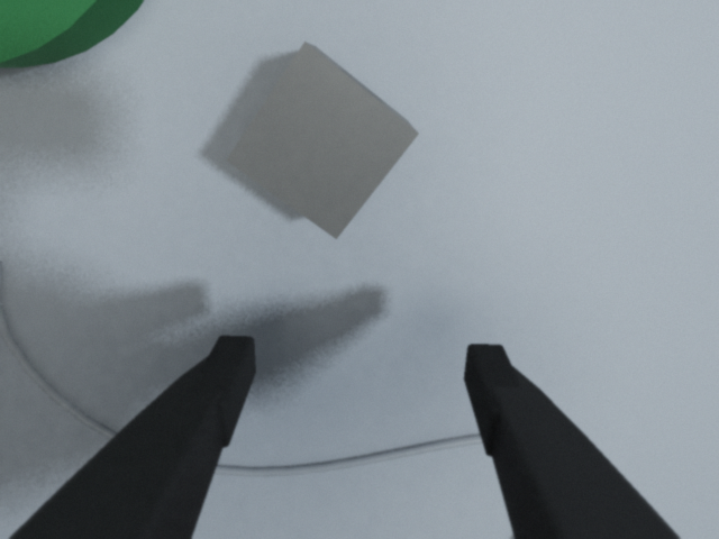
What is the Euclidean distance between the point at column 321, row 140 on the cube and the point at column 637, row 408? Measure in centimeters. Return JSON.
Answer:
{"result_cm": 15.1}
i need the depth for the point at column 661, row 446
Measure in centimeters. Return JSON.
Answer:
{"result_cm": 19.6}
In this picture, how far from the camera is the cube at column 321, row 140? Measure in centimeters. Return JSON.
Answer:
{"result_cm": 12.3}
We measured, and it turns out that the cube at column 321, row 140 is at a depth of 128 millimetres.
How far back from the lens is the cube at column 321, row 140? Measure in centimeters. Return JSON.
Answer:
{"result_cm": 12.8}
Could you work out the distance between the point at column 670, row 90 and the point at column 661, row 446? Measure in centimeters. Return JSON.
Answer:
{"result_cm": 13.4}
